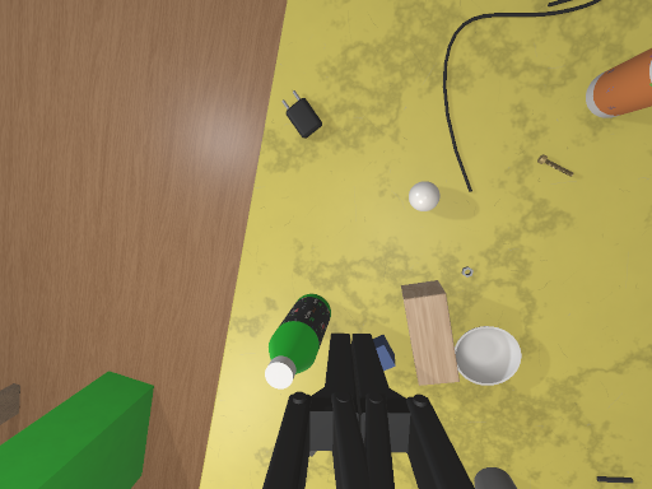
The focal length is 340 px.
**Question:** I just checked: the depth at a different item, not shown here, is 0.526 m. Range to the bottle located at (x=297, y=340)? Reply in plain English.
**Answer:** The camera sees the bottle located at (x=297, y=340) at a depth of 0.38 m.

